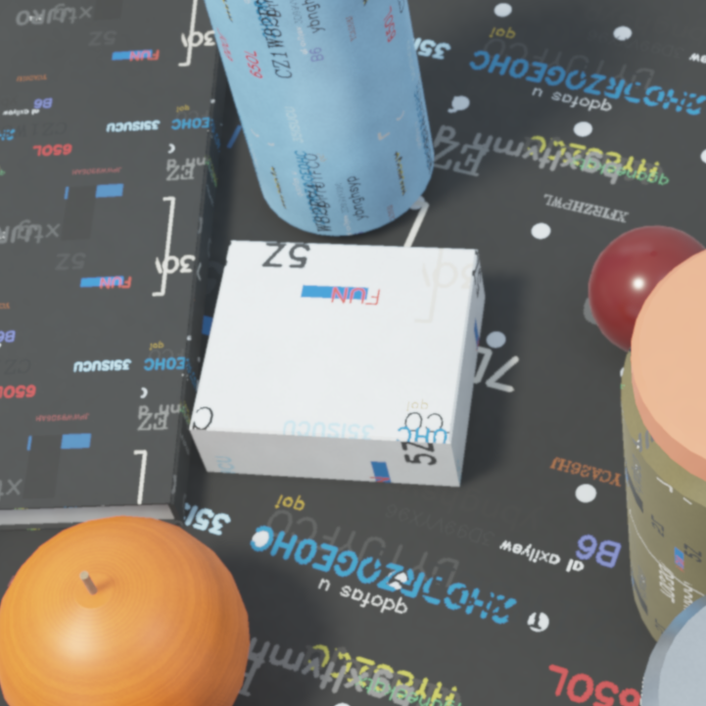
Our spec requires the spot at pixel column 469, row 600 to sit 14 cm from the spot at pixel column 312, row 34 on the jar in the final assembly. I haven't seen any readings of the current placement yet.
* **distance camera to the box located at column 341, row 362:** 63 cm
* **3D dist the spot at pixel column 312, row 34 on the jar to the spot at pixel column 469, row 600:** 18 cm
